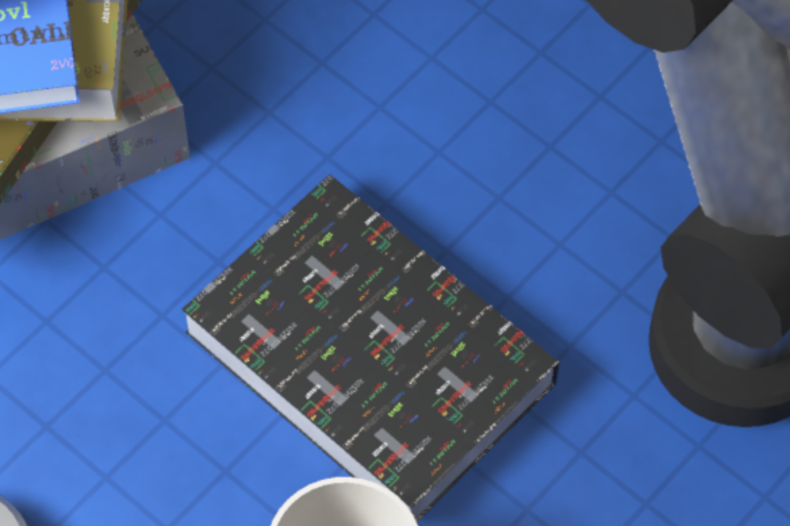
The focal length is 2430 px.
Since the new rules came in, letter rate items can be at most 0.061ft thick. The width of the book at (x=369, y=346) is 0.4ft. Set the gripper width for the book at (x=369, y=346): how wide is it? 0.4ft, as you mentioned.
